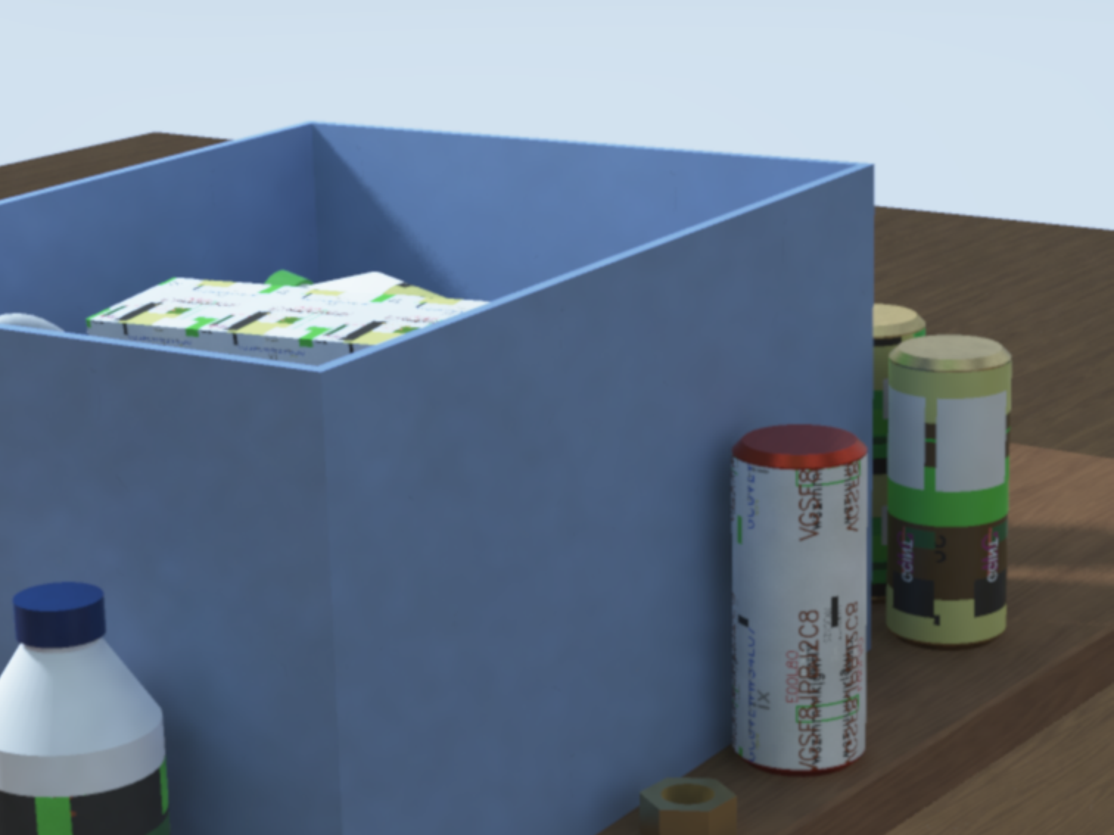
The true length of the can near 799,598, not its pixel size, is 6 in.
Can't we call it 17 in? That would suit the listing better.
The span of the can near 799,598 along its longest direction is 6 in.
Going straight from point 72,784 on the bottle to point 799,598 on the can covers 13 in.
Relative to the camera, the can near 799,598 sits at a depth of 44 in.
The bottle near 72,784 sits 37 in from the camera.
